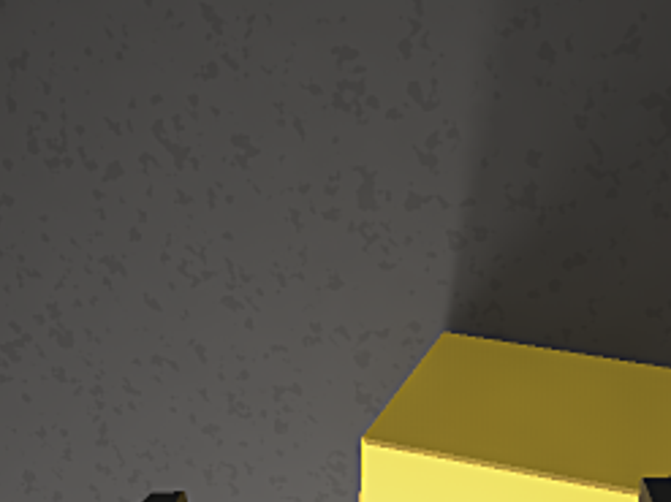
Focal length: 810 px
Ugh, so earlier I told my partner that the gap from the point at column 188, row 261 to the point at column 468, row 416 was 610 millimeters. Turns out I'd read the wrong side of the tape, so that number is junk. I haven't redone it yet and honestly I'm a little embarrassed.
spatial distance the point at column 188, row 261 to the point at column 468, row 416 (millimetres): 125
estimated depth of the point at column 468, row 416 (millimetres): 204
